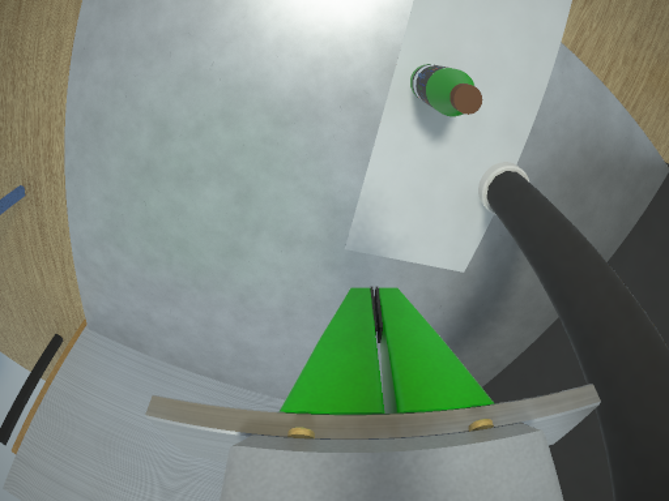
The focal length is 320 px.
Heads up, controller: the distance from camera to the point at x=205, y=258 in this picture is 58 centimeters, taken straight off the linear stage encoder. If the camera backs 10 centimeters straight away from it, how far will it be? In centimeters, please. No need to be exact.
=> 68 centimeters
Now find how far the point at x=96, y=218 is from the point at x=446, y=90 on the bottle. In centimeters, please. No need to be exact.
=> 65 centimeters
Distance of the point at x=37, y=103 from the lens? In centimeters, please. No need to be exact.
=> 107 centimeters
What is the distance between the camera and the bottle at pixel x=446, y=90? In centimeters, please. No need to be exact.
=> 28 centimeters
